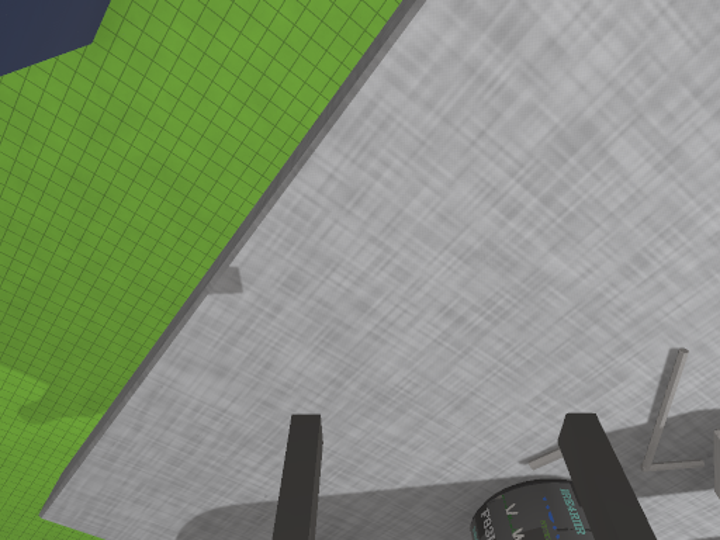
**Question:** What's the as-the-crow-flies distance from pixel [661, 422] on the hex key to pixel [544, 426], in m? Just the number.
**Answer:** 0.051

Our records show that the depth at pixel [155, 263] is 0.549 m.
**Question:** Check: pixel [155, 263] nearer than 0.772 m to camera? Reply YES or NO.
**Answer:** YES

